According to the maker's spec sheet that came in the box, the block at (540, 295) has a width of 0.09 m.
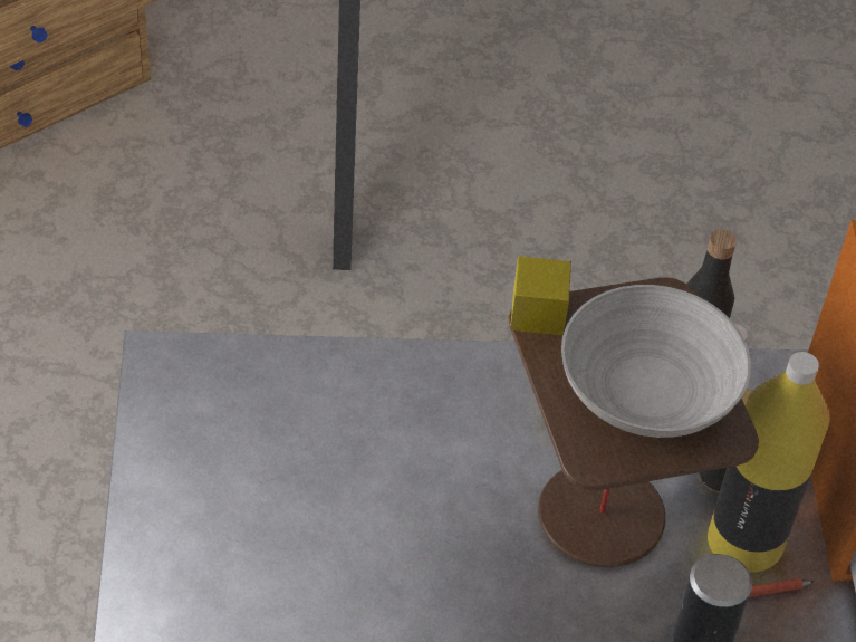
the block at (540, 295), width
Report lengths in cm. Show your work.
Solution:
Real size = 9.0 cm (from the question)
So the width is 9.0 cm.
